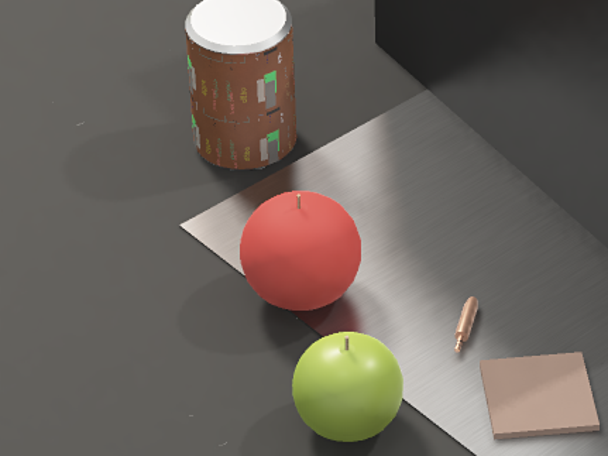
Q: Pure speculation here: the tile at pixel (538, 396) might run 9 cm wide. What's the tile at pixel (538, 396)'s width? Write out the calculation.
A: Depth ~ 154.3 cm
Edges: (487, 400), (589, 391)
Apparent size = sqrt((589 - 487)**2 + (400 - 391)**2) = 102 px
Focal length ~ 2440 px
Actual size = depth * apparent size / focal length = 154.3 * 102 / 2440 = 6.5 cm
